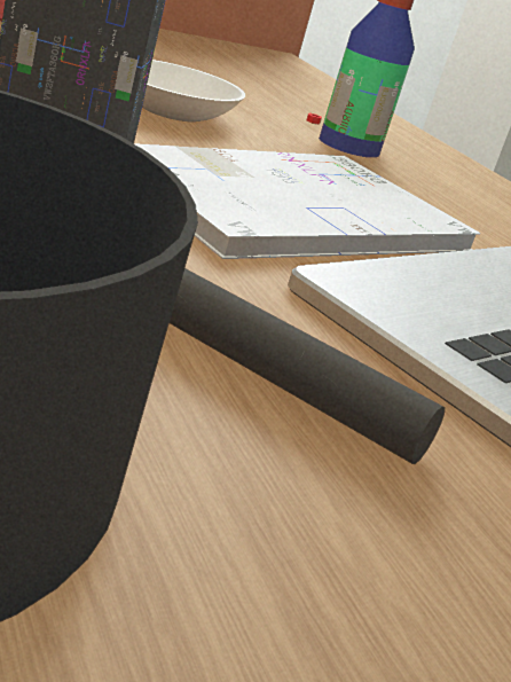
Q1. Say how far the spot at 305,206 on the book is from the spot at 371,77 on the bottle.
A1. 23.5cm

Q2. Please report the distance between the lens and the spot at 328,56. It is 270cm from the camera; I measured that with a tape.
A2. 270cm

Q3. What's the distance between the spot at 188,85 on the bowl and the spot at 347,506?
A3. 52.2cm

